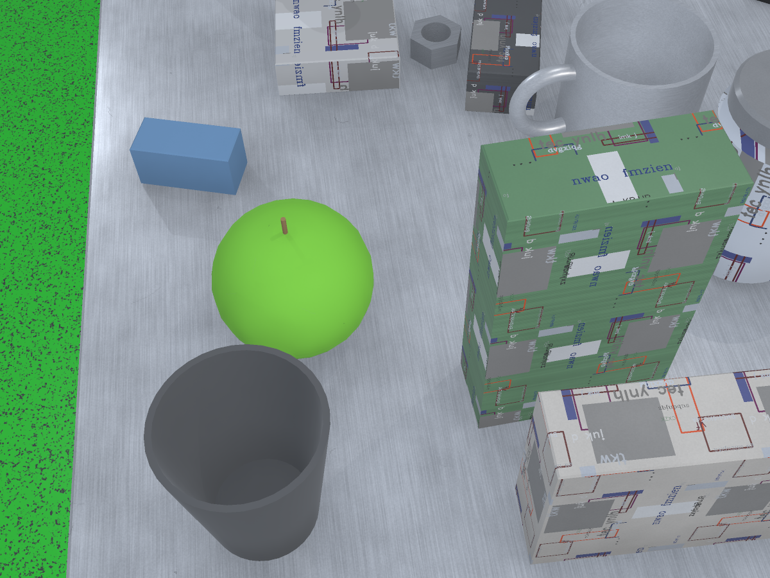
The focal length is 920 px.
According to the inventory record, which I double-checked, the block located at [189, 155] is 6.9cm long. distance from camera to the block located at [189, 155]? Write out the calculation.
True size ≈ 6.9 cm (from the question)
Edges: (130, 148), (246, 162)
Apparent size = √((246 - 130)² + (162 - 148)²) = 117 px
Distance from the camera = focal length × true size / apparent size = 920 × 6.9 / 117 = 54.3 cm
